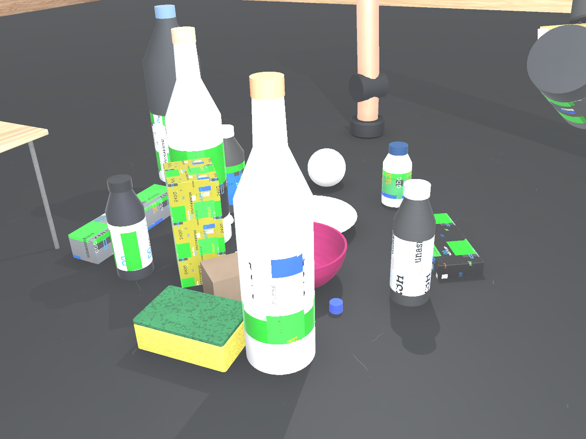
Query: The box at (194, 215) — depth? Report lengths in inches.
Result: Approx. 27.6 inches.
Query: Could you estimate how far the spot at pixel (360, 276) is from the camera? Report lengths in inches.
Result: Approx. 29.7 inches.
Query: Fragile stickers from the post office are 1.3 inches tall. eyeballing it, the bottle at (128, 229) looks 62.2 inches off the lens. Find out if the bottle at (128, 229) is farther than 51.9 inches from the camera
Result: Nope.
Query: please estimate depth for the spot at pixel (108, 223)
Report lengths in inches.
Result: Approx. 28.9 inches.
